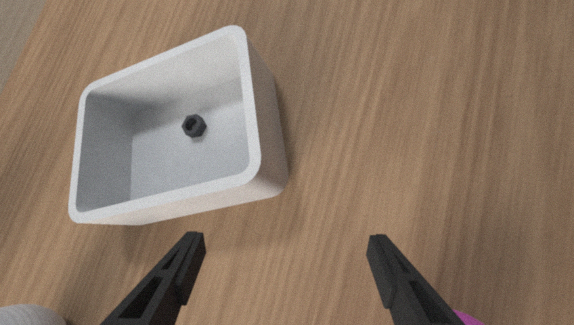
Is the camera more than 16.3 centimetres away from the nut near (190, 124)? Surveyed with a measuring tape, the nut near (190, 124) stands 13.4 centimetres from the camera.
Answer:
No.
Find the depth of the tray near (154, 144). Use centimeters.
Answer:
That's 14.1 centimetres.
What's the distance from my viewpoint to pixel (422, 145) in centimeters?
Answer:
It's 10.1 centimetres away.
